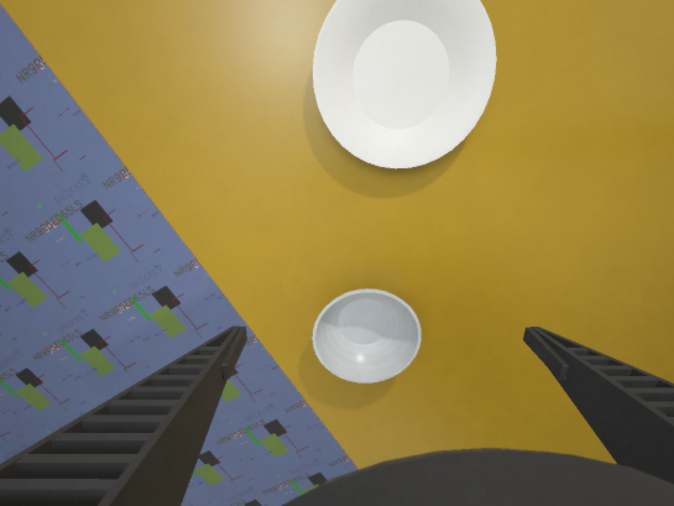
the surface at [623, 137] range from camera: 30.8 cm
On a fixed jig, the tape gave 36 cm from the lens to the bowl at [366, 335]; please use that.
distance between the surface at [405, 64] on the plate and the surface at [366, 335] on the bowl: 25.3 cm
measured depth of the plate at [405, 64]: 27.8 cm
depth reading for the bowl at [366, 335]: 36 cm
